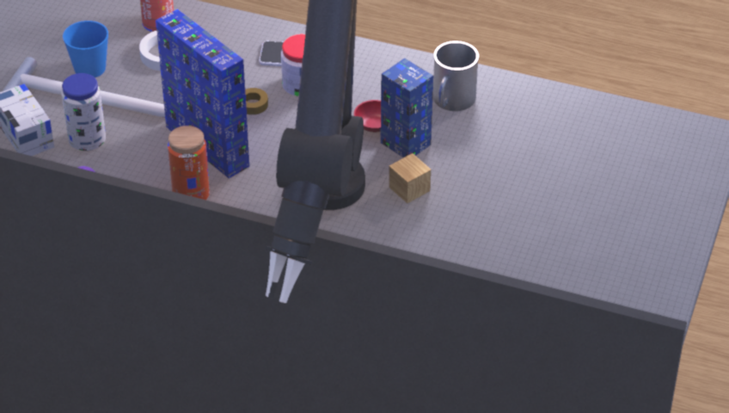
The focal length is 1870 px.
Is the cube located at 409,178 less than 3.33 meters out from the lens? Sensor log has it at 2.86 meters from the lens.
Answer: Yes.
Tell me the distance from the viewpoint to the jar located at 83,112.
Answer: 2.91 meters.
